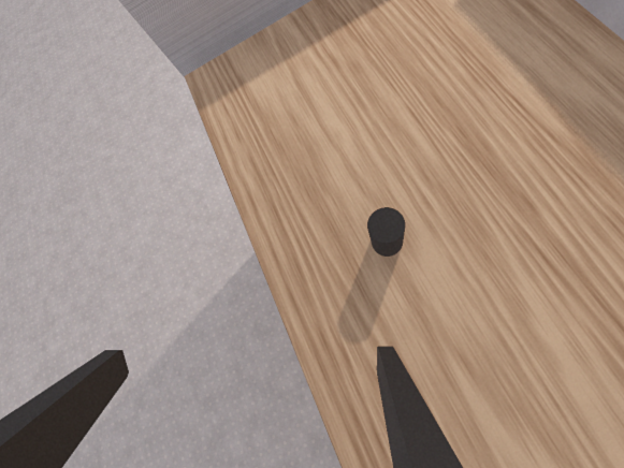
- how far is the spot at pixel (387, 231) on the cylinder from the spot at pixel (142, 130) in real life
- 1.85 metres
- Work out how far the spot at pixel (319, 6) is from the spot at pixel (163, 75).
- 1.642 metres
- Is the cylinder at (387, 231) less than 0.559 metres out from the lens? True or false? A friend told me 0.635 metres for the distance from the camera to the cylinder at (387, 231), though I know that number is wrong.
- true
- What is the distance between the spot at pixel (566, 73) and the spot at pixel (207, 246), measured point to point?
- 1.352 metres
